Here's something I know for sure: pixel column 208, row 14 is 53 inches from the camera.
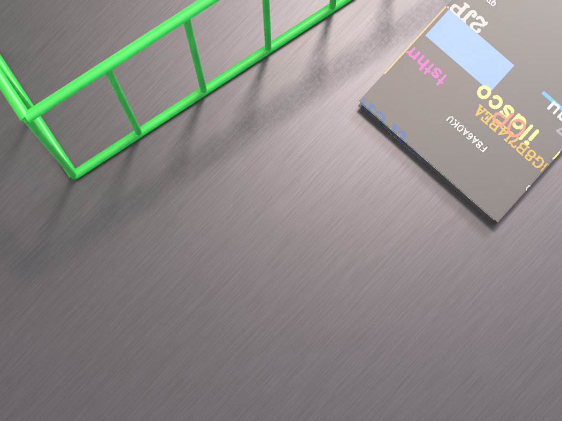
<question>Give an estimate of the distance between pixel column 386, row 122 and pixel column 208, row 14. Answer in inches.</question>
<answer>about 7.2 inches</answer>
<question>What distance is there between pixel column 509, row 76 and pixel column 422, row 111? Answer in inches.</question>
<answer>about 3.2 inches</answer>
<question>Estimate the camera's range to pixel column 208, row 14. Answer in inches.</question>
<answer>53 inches</answer>
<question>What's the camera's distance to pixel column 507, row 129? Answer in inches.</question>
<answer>about 51.6 inches</answer>
